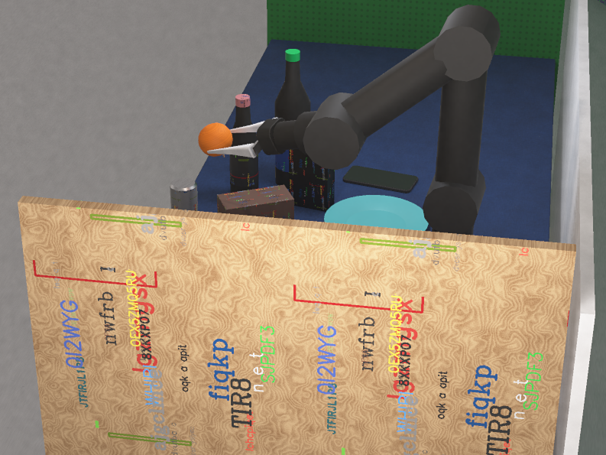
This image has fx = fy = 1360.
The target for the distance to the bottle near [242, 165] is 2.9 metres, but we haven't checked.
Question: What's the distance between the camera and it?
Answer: 2.82 metres.

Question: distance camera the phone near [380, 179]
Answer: 2.95 metres.

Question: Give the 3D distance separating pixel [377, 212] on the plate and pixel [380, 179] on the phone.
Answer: 0.15 metres.

